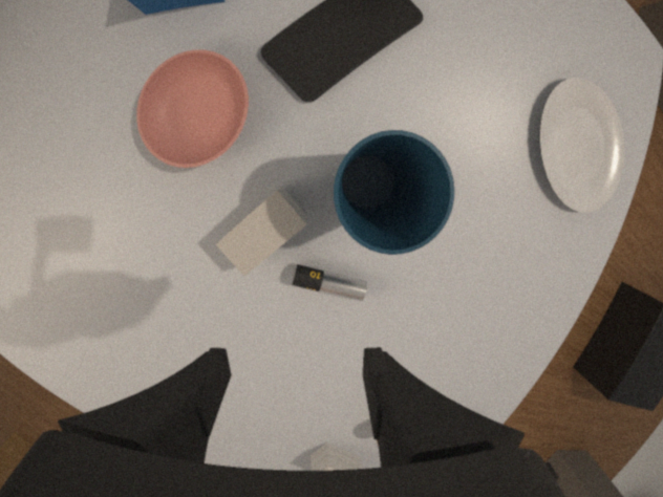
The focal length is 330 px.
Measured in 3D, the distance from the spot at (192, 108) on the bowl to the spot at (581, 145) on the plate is 42.9 centimetres.
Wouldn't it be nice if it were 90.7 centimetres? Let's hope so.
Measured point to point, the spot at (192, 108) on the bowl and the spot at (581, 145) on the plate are 42.9 centimetres apart.
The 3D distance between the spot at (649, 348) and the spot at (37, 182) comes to 222.7 centimetres.
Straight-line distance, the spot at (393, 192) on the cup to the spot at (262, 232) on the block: 12.4 centimetres.
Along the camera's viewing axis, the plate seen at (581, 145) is 29.6 centimetres out.
